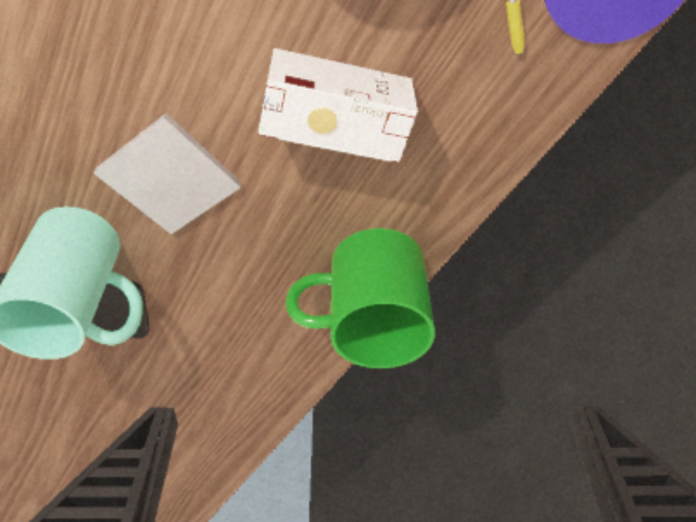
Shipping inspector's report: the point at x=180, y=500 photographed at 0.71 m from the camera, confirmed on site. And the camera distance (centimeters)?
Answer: 71cm.
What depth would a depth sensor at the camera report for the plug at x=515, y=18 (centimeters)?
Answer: Roughly 32.7cm.
